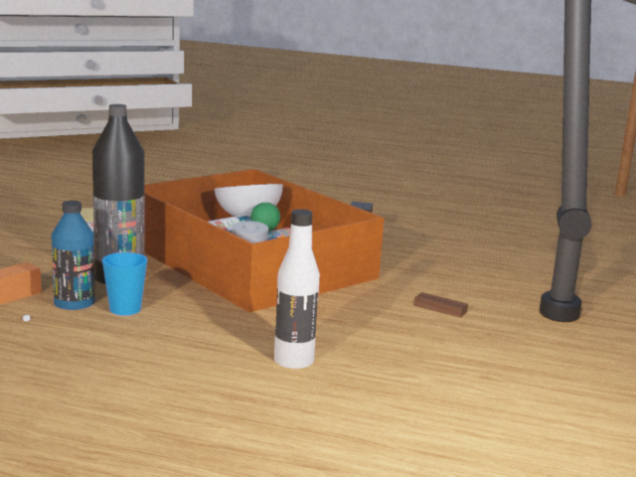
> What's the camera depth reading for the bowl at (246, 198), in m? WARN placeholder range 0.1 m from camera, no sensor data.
The camera sees the bowl at (246, 198) at a depth of 1.77 m.
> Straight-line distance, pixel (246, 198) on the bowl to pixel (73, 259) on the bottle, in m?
Going straight from pixel (246, 198) on the bowl to pixel (73, 259) on the bottle covers 0.41 m.
